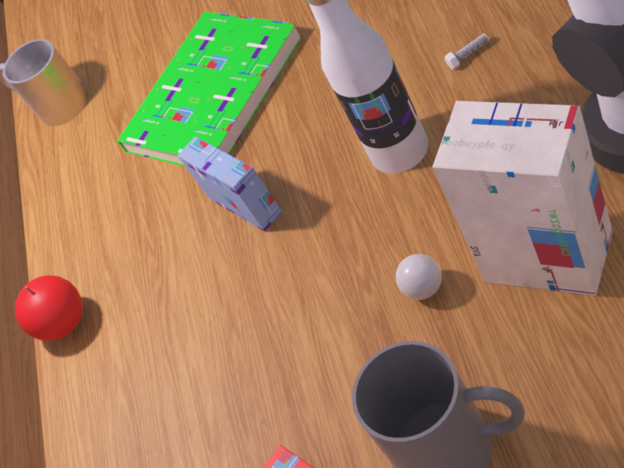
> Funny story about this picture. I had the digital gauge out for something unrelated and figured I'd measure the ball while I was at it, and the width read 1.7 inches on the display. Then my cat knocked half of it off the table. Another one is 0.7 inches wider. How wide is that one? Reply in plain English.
It works out to 2.4 inches.
